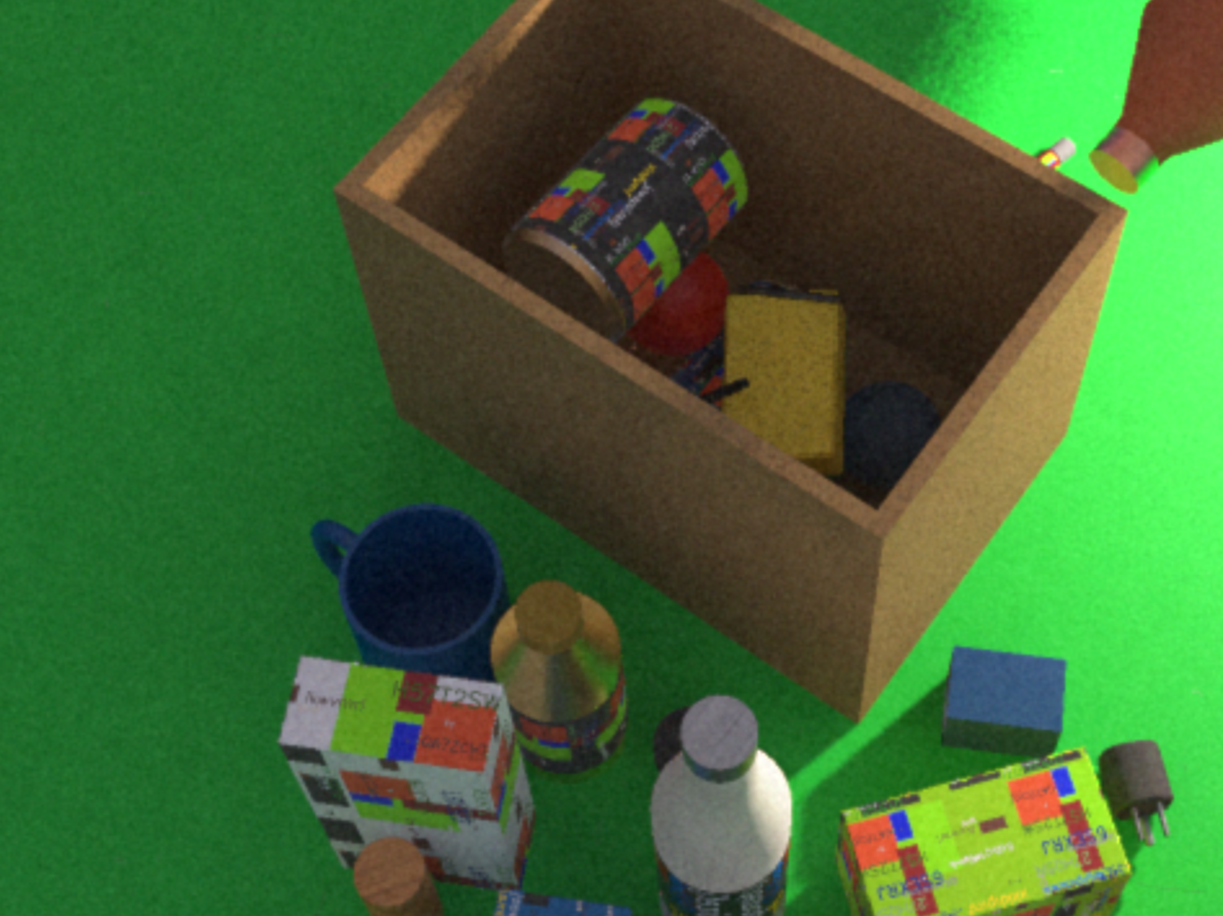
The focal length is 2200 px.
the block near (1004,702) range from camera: 42 inches.
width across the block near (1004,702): 2 inches.
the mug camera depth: 44 inches.
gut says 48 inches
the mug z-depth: 44 inches.
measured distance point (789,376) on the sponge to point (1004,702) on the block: 7 inches.
